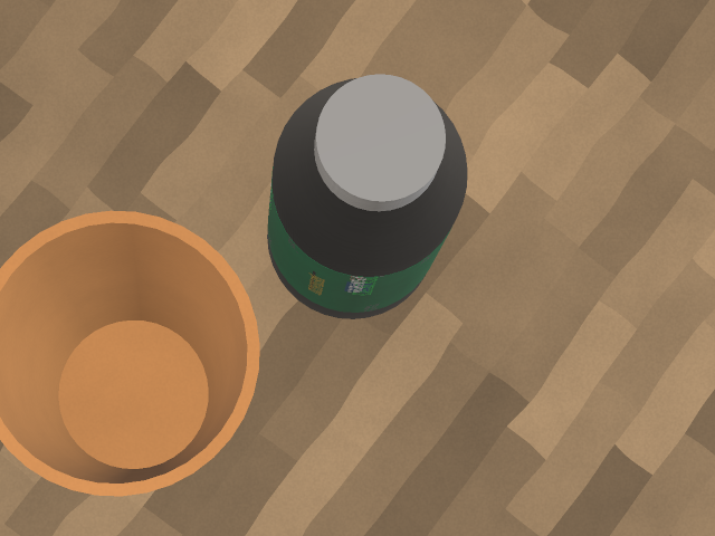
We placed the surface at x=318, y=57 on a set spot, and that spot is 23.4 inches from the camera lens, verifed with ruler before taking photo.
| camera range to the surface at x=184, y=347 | 22.8 inches |
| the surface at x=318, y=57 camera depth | 23.4 inches |
